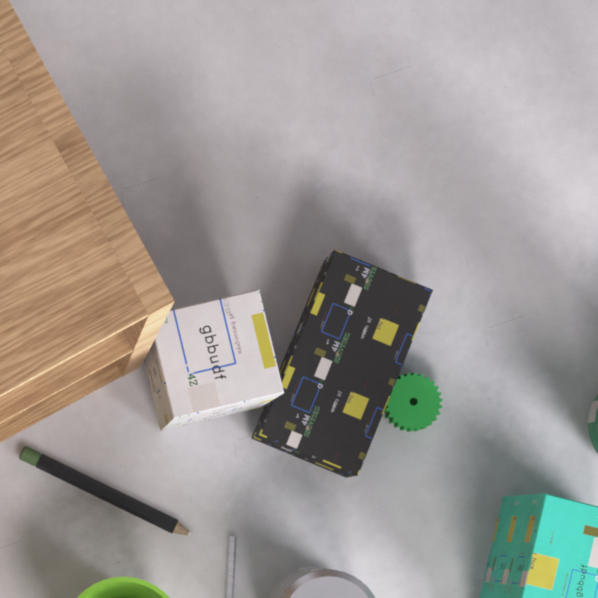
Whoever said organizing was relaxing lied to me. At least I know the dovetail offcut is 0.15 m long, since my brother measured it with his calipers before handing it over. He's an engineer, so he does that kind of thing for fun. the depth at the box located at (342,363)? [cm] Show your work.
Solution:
Actual span ≈ 13.1 cm
Edges: (303, 459), (381, 269)
Span in the image = sqrt((381 - 303)^2 + (459 - 269)^2) = 205 px
Focal length ≈ 2790 px
Depth = focal length * actual span / span in the image = 2790 * 13.1 / 205 = 178.3 cm
